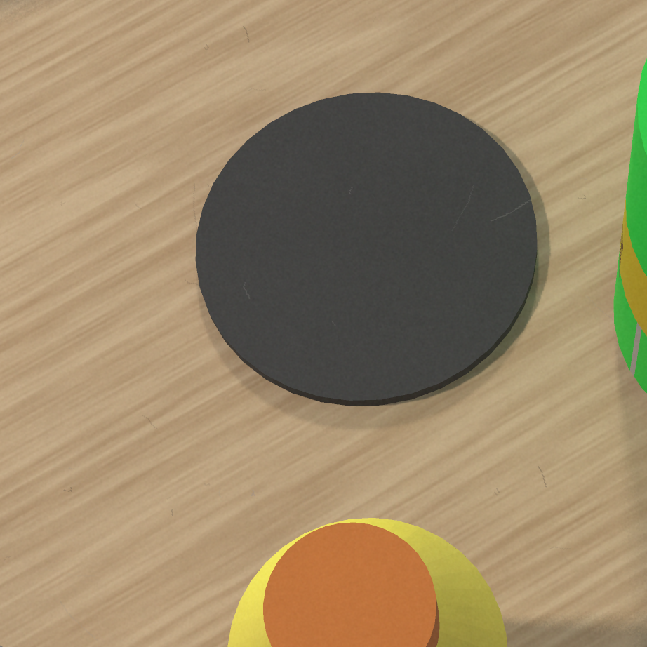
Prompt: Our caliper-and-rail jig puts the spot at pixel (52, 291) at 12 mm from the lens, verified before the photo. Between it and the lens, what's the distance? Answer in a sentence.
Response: It looks closer to 462 mm, so I'd double-check that 12 mm.

